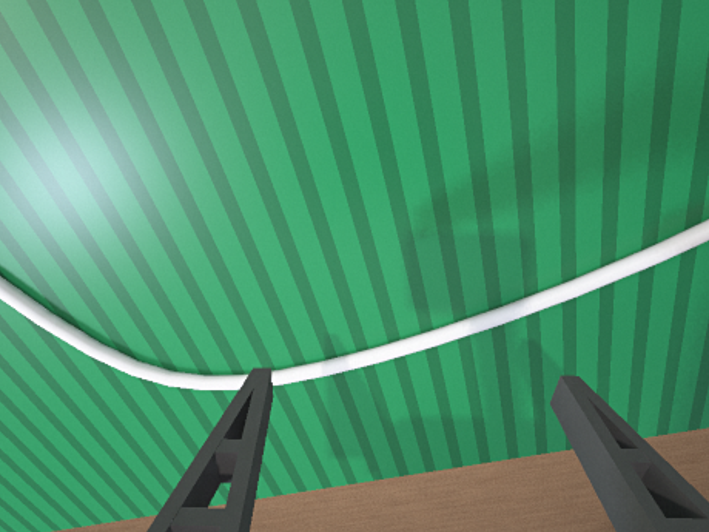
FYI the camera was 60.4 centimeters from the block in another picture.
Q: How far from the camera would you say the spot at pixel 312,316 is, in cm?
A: 15.1
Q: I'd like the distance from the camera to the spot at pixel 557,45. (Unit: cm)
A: 10.9
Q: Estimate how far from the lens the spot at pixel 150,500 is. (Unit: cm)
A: 20.6
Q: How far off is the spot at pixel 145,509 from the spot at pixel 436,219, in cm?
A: 20.1
